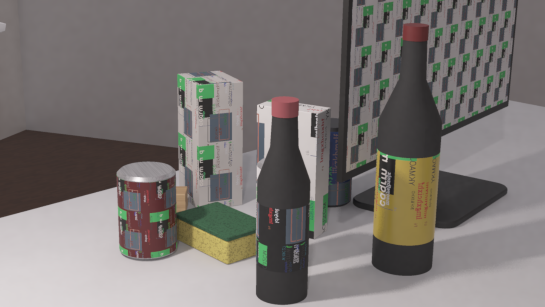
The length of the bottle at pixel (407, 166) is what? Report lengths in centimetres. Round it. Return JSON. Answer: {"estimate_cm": 31}
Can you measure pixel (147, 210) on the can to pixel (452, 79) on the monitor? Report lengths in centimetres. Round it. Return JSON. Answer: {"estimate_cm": 52}
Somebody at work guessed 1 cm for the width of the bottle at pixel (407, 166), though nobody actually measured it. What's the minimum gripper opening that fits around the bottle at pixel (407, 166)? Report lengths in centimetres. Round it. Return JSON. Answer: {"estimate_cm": 7}
